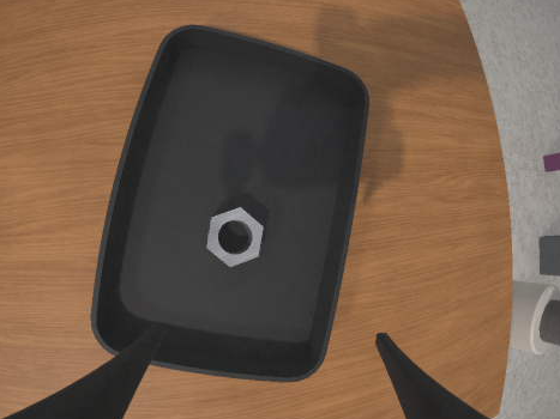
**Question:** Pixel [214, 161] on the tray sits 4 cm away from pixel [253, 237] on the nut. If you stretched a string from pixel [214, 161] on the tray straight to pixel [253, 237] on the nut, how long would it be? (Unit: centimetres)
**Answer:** 4

